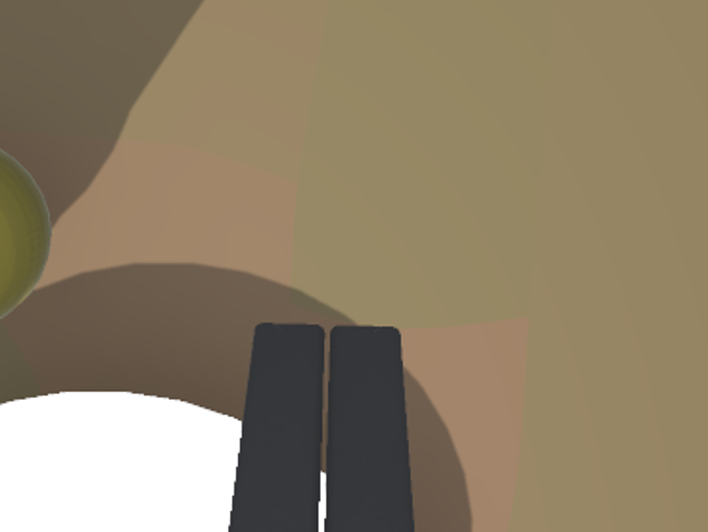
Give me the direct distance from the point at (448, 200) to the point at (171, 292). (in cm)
6.5 cm
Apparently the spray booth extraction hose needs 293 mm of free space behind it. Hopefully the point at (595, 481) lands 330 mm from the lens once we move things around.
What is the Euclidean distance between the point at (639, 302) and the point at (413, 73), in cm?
7.3 cm
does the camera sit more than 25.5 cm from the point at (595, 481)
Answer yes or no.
No
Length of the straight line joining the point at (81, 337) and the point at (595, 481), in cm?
12.5 cm
